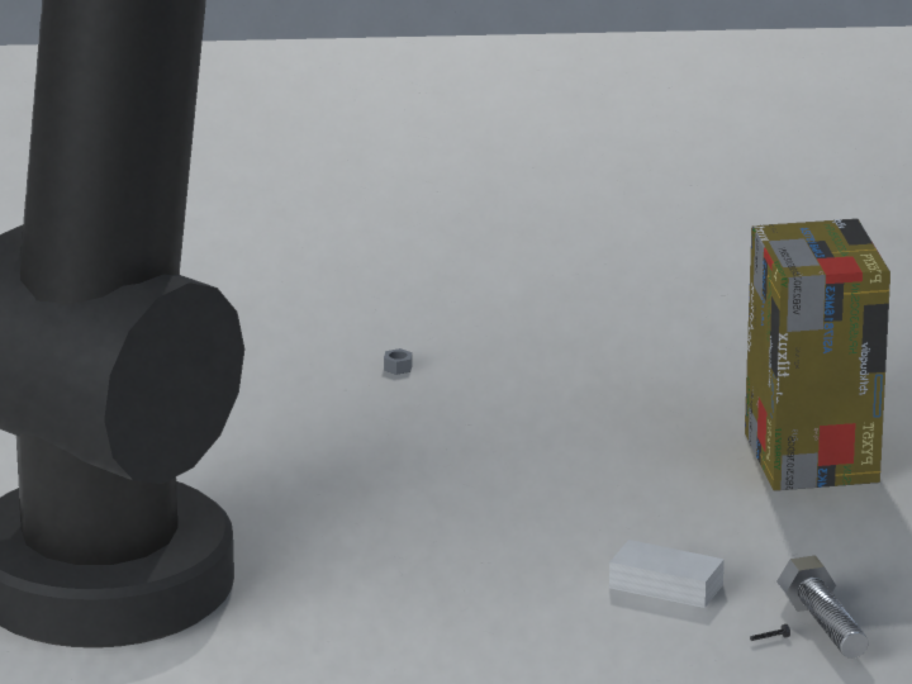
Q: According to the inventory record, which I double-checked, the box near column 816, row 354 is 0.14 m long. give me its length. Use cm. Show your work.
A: Physical size ≈ 14.0 cm (from the question)
Answer: 14.0 cm
